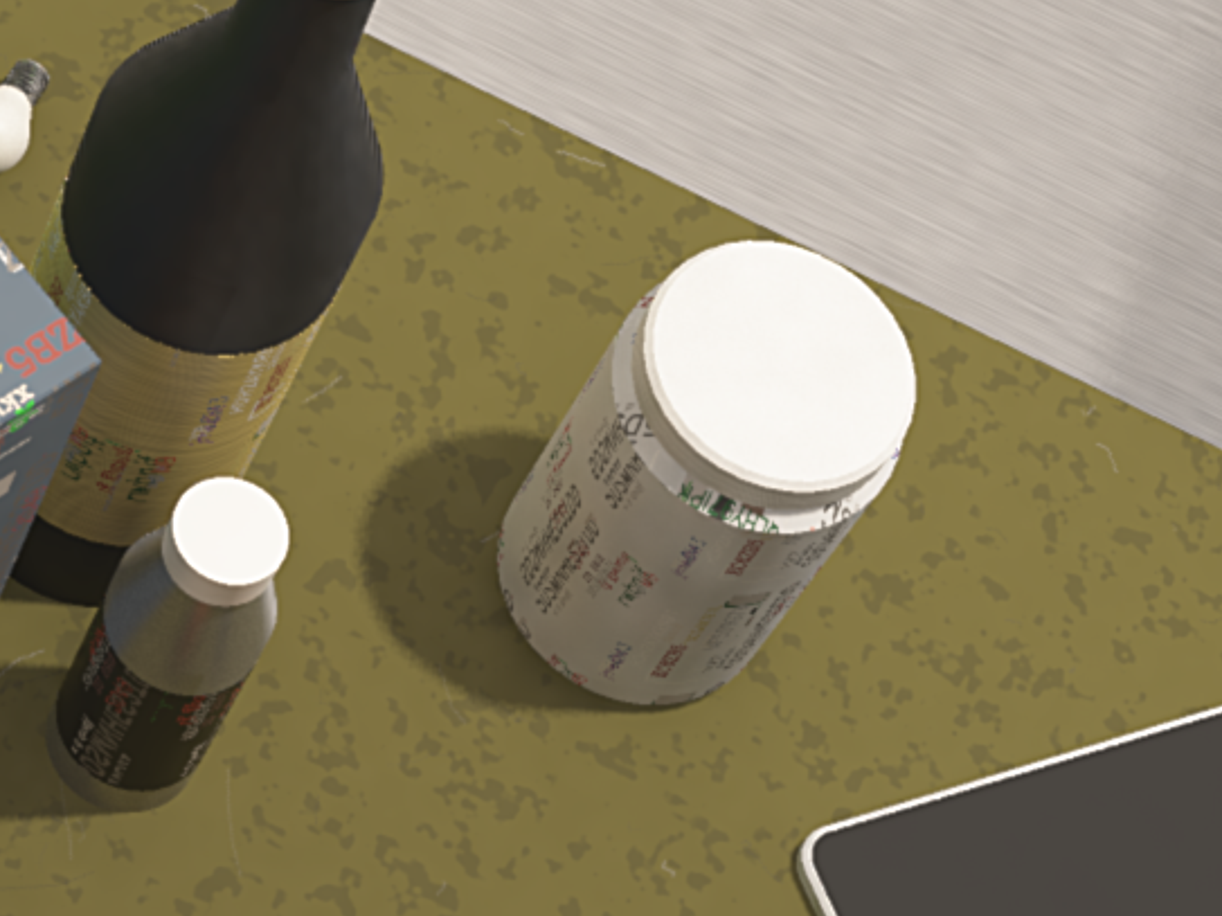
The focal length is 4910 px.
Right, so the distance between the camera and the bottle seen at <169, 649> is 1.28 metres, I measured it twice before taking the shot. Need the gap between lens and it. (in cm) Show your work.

Distance from the camera: about 128.0 cm (from the question)
There's nothing to calculate: the depth is 128.0 cm.
